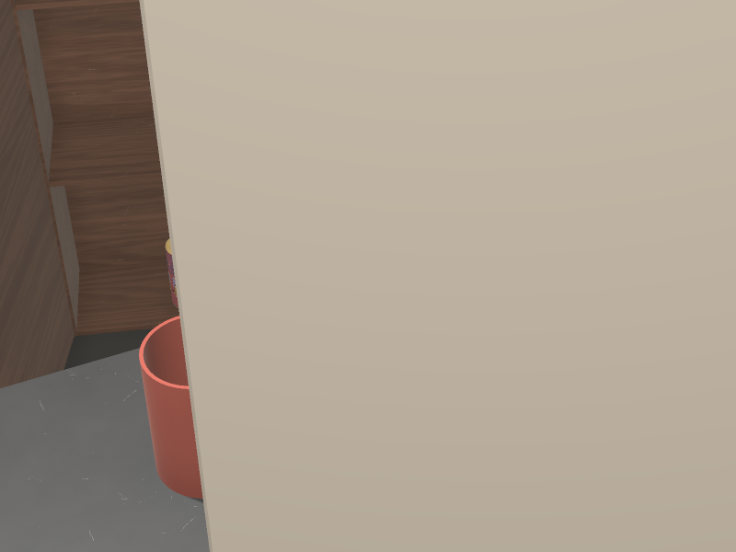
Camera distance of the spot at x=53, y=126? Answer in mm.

2297 millimeters.

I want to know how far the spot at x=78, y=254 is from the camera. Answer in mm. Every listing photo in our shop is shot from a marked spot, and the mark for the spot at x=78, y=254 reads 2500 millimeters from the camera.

2500 millimeters.

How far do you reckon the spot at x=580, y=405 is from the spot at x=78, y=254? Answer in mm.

2009 millimeters.

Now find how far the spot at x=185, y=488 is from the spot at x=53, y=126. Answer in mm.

1335 millimeters.

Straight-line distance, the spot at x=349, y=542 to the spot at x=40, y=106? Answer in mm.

1669 millimeters.

